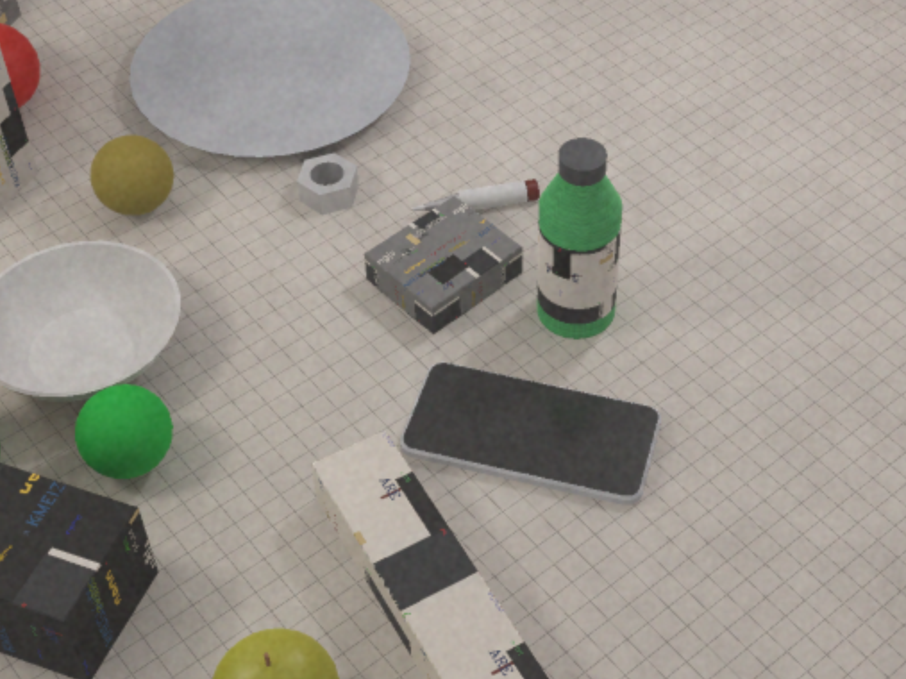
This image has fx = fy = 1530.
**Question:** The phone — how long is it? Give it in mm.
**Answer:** 154 millimetres

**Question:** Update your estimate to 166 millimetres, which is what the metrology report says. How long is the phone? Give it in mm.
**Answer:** 166 millimetres

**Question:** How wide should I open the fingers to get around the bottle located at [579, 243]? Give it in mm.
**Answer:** 55 millimetres

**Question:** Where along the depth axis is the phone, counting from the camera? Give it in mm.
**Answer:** 1032 millimetres

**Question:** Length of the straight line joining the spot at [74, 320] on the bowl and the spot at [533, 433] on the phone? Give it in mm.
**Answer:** 345 millimetres

